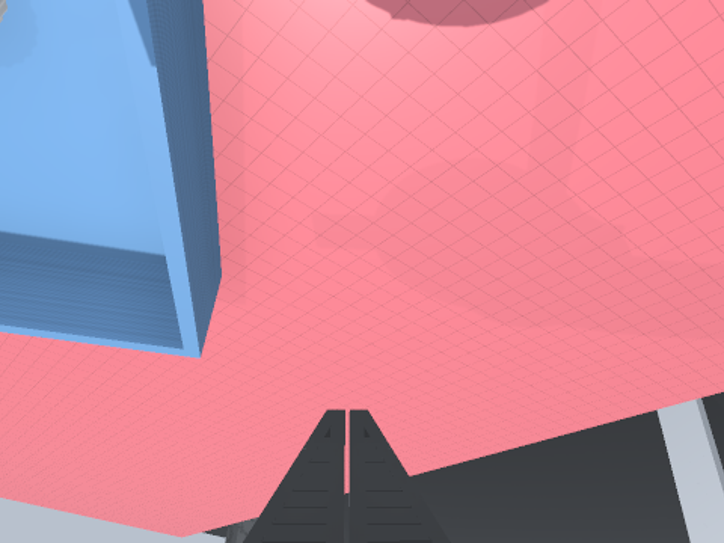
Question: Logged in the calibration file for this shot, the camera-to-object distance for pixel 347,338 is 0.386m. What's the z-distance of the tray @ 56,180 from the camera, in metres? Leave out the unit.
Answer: 0.275

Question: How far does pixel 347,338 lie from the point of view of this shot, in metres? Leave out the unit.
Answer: 0.386

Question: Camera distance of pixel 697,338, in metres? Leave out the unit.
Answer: 0.357

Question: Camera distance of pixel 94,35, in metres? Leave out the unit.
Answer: 0.211

